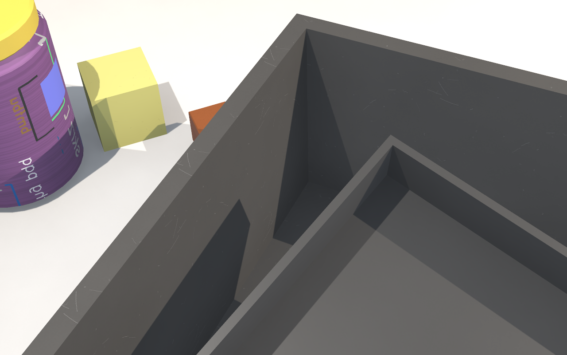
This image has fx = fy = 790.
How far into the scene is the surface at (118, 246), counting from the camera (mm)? 318 mm.
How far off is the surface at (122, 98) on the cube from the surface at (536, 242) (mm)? 283 mm.
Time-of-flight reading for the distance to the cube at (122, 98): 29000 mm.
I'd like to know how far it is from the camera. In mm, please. Roughly 508 mm. The 29000 mm figure must have the wrong number or unit.
